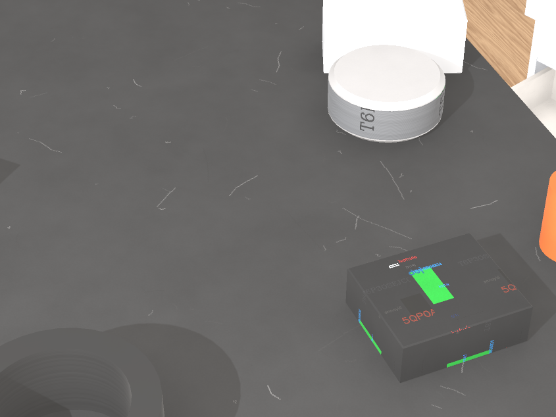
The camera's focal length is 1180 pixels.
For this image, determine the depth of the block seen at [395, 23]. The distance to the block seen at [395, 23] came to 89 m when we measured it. About 89 cm, going by the photo. Is 89 m a typo?
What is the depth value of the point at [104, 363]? 62.4 cm
